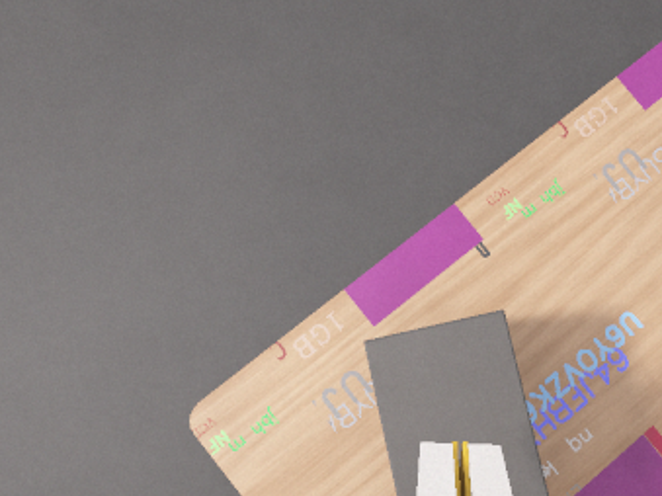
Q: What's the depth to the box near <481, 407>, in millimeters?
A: 147 millimetres
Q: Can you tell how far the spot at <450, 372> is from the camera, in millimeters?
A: 150 millimetres
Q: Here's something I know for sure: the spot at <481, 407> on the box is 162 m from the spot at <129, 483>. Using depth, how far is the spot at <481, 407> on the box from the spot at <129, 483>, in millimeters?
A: Roughly 162 millimetres. The 162 m figure must have the wrong number or unit.
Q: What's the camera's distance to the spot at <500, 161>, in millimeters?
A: 243 millimetres
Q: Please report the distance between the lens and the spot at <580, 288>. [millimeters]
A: 226 millimetres
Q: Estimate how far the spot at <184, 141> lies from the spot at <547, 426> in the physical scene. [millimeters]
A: 206 millimetres
